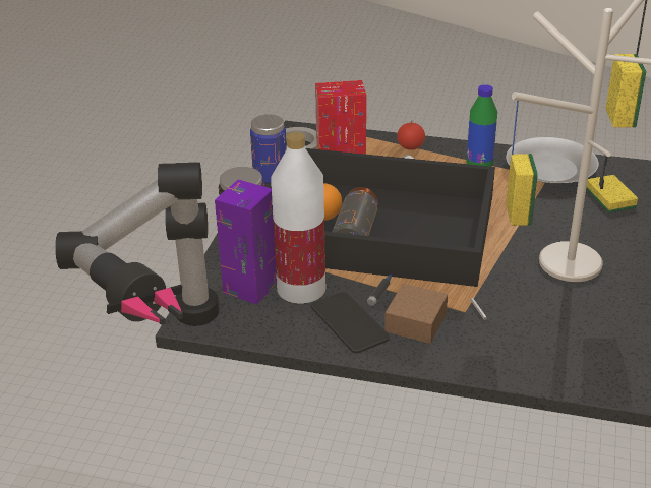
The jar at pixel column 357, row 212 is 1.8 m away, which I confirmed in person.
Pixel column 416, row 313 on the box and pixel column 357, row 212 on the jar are 0.3 m apart.
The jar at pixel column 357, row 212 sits 1.8 m from the camera.
